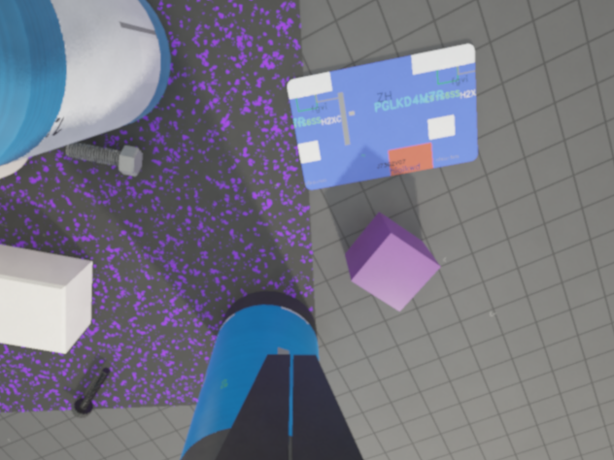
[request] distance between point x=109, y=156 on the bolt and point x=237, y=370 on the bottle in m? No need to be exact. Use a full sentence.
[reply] The 3D distance between point x=109, y=156 on the bolt and point x=237, y=370 on the bottle comes to 0.12 m.
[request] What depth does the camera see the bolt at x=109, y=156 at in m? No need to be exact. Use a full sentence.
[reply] The camera sees the bolt at x=109, y=156 at a depth of 0.19 m.
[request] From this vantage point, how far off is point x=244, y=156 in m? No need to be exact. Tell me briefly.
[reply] Point x=244, y=156 is at a depth of 0.2 m.
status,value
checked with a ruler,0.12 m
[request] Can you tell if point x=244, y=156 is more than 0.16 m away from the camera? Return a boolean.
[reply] false
